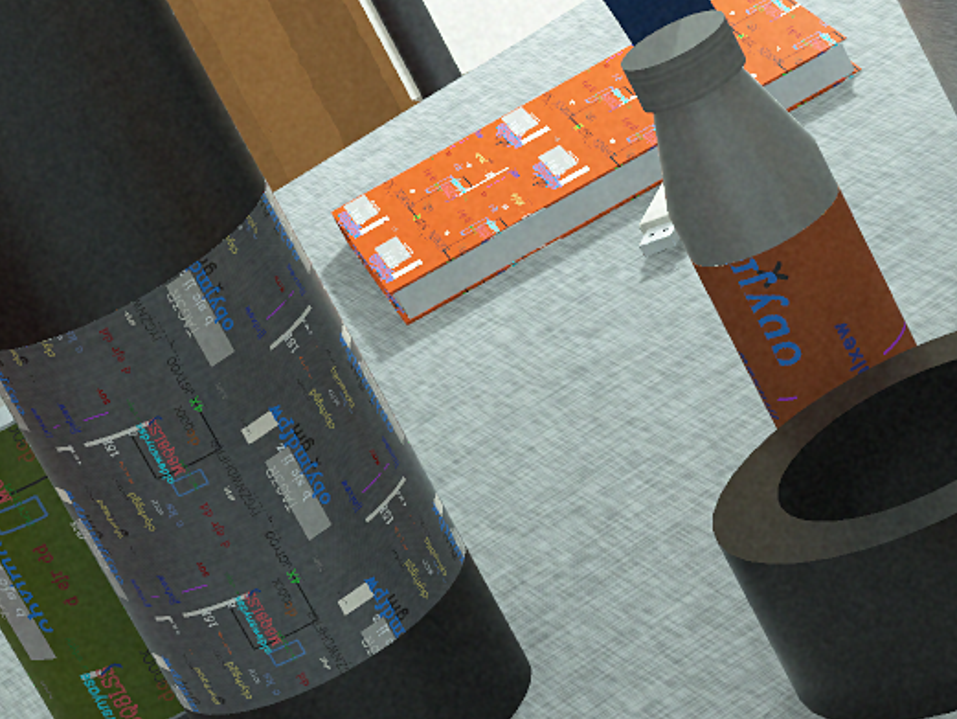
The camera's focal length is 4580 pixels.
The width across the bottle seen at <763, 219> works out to 4.3 cm.
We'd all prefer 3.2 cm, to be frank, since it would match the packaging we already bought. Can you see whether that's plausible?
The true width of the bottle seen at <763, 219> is 4.3 cm.
